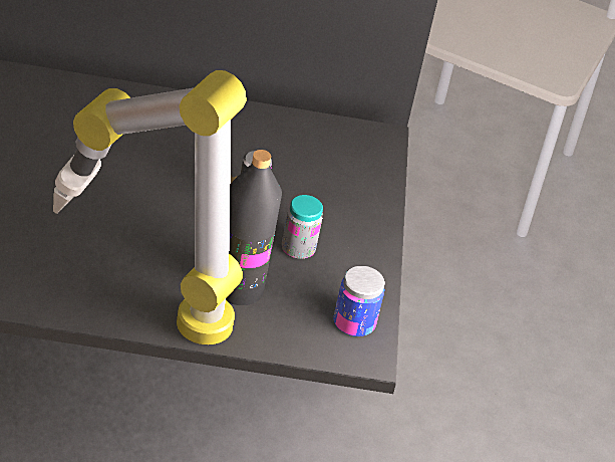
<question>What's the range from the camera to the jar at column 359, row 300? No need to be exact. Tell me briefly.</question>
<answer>It's roughly 10 feet from the lens.</answer>
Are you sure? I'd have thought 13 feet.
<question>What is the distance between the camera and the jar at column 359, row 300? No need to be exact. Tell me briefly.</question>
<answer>10 feet from the camera.</answer>
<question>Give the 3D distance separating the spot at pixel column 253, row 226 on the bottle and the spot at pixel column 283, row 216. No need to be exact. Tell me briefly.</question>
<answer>Roughly 1 foot in a straight line.</answer>
